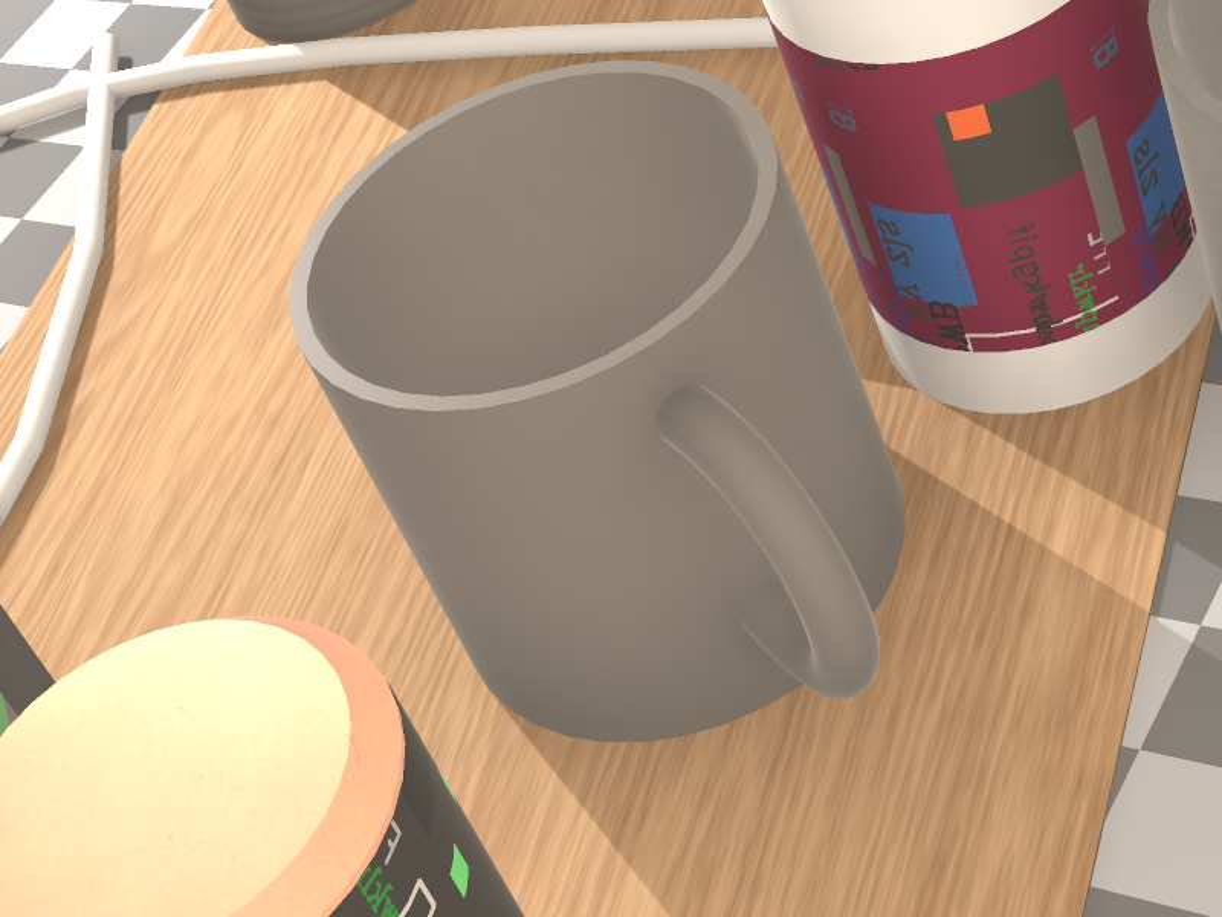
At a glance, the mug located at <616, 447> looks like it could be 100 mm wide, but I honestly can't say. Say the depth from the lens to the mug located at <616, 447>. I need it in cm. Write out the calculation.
True size ≈ 7.7 cm
Edges: (382, 498), (842, 330)
Apparent size = √((842 - 382)² + (498 - 330)²) = 490 px
Focal length ≈ 2750 px
Distance = focal length · true size / apparent size = 2750 · 7.7 / 490 = 43.2 cm
